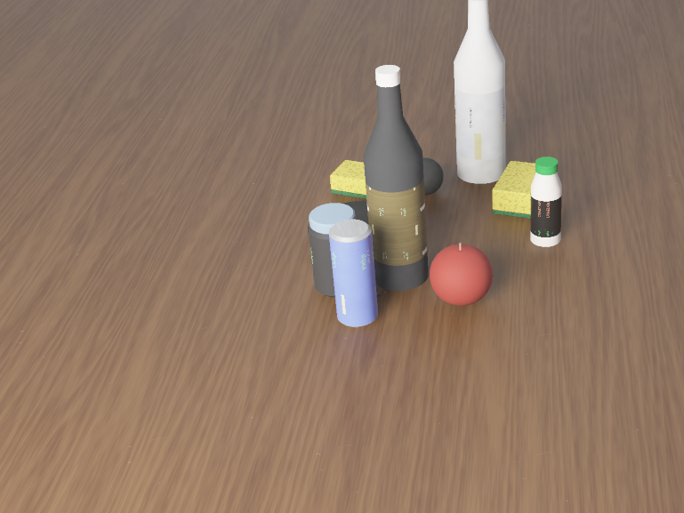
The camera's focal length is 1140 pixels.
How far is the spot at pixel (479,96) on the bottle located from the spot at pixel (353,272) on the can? 0.42 m
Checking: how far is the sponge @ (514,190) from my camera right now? 1.65 m
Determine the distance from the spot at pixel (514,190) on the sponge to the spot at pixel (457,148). 0.15 m
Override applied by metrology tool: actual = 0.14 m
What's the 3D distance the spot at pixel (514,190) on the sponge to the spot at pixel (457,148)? 0.14 m
